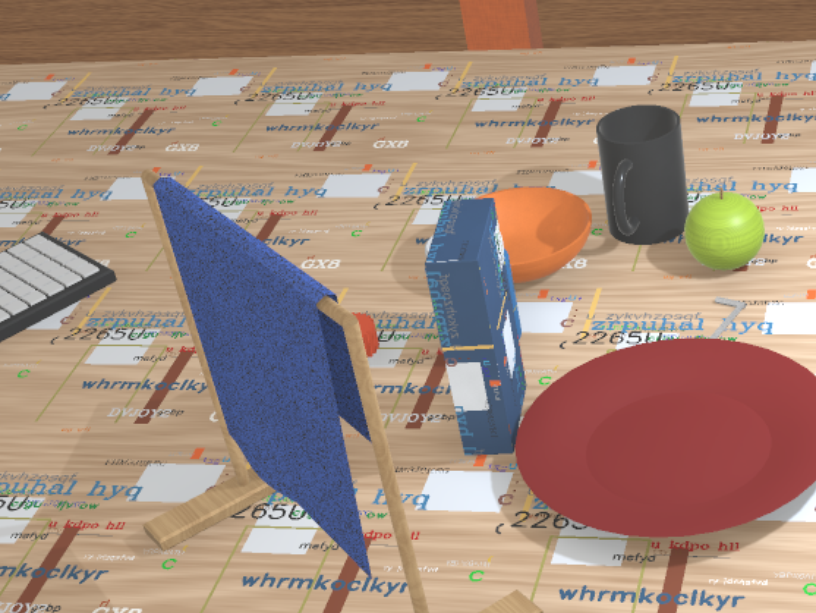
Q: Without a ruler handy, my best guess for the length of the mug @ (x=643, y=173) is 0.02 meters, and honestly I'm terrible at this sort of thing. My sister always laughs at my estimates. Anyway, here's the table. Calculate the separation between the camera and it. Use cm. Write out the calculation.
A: Actual size ≈ 12.7 cm
Edges: (636, 106), (650, 244)
Size in the image = sqrt((650 - 636)^2 + (244 - 106)^2) = 139 px
Focal length ≈ 1650 px
Distance = focal length * actual size / size in the image = 1650 * 12.7 / 139 = 150.8 cm
